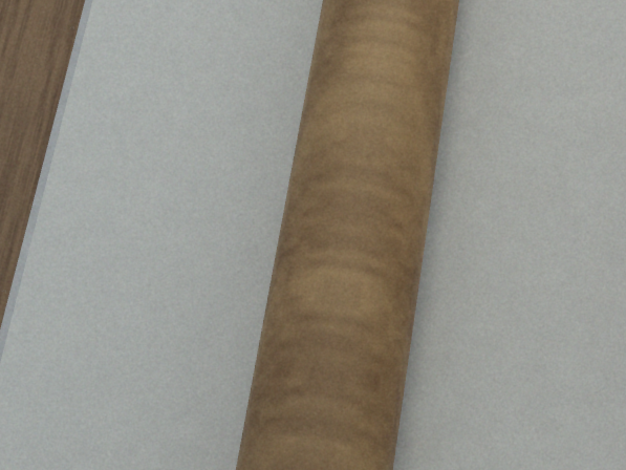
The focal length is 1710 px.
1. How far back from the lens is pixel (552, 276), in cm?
30.7 centimetres.
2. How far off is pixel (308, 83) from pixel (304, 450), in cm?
7.4 centimetres.
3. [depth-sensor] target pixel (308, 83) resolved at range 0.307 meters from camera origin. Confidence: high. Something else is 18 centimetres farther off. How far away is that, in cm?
48.7 centimetres.
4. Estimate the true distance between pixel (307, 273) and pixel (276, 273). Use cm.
0.9 centimetres.
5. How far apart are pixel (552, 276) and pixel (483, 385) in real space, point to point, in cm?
2.5 centimetres.
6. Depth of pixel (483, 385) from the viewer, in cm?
29.7 centimetres.
